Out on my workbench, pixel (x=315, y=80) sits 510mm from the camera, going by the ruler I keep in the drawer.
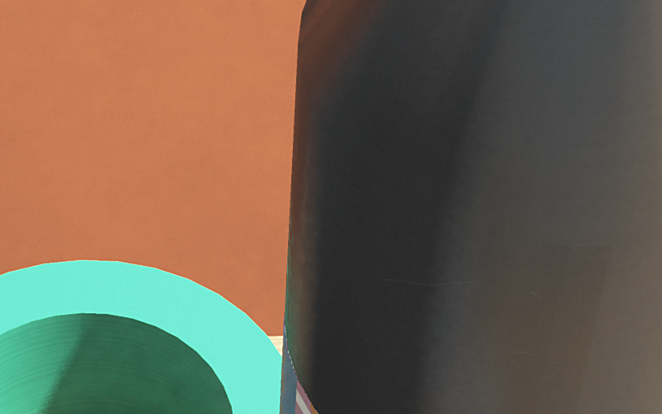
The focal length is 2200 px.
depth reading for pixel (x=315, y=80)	510mm
